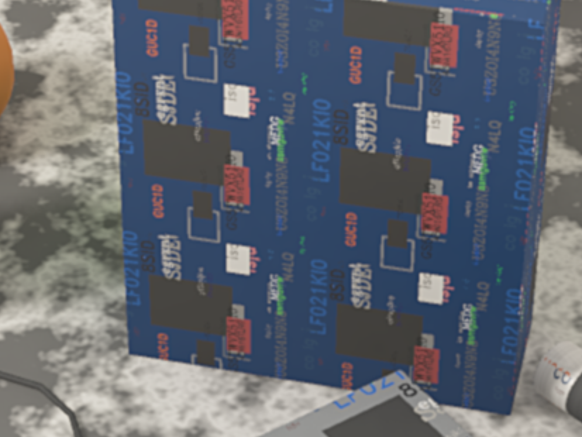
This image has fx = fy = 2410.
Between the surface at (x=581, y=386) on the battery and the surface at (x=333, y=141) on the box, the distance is 15.4 cm.
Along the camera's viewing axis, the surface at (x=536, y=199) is 99.2 cm out.
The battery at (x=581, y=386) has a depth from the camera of 101.2 cm.
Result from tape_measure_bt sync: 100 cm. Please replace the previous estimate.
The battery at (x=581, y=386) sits 100 cm from the camera.
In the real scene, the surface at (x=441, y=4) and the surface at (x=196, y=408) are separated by 22.1 cm, point to point.
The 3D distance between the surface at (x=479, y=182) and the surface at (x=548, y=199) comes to 19.4 cm.
